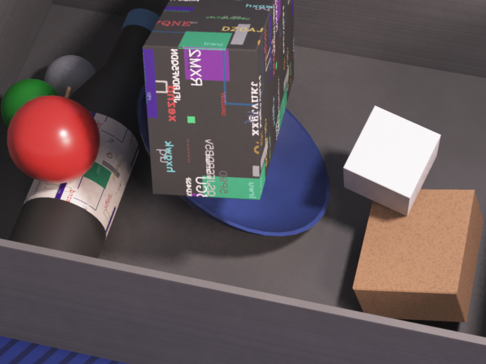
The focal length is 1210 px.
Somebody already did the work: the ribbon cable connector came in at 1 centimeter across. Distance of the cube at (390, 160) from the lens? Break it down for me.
Actual size ~ 5.0 cm
Opposite edges: (355, 143), (426, 176)
Size in the image = sqrt((426 - 355)**2 + (176 - 143)**2) = 78 px
Depth = focal length * actual size / size in the image = 1210 * 5.0 / 78 = 77.6 cm
